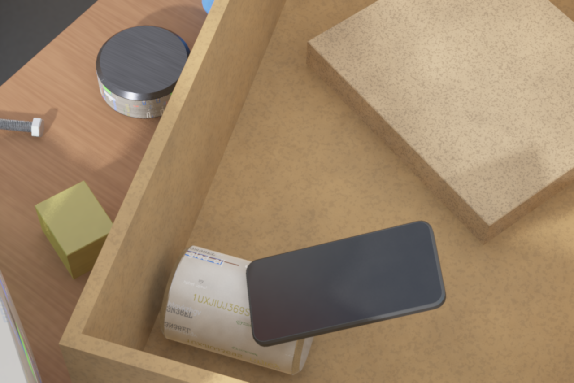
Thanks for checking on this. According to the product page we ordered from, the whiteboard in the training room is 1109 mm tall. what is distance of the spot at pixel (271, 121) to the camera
approx. 1036 mm
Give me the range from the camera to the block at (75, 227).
approx. 931 mm
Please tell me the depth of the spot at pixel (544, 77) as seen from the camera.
approx. 1027 mm
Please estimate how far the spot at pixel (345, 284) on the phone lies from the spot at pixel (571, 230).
approx. 248 mm
